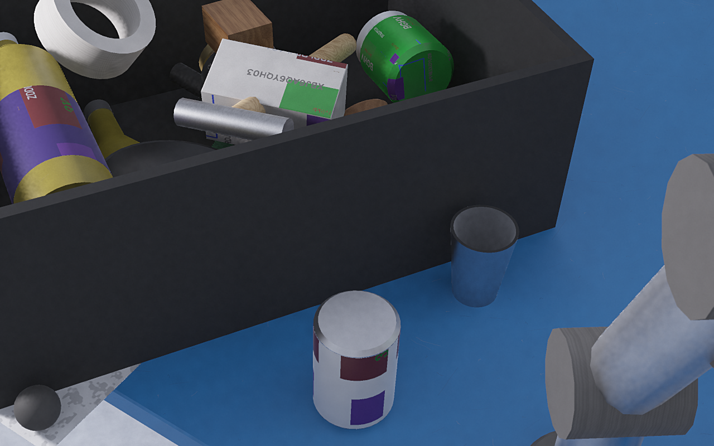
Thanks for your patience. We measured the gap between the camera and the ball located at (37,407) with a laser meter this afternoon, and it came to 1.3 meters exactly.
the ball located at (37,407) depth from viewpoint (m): 1.3
